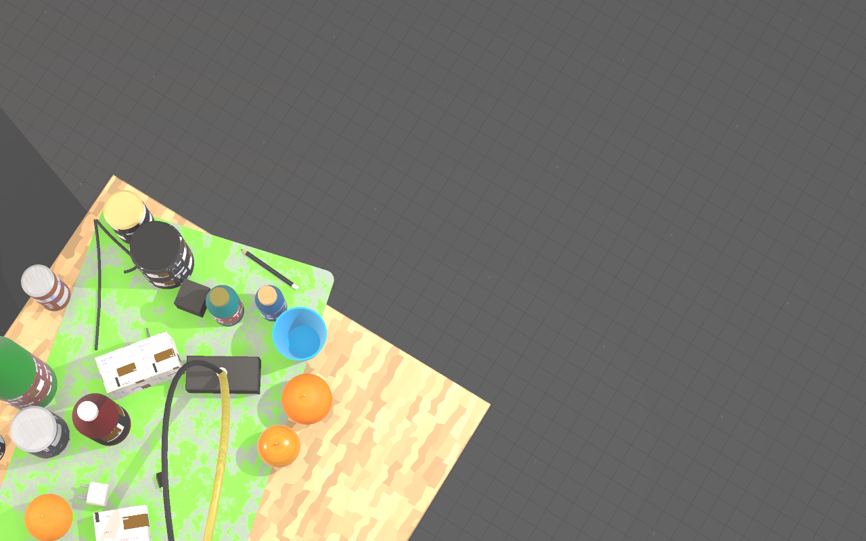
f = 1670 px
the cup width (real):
0.3 ft
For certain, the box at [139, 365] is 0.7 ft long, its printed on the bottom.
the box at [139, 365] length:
0.7 ft
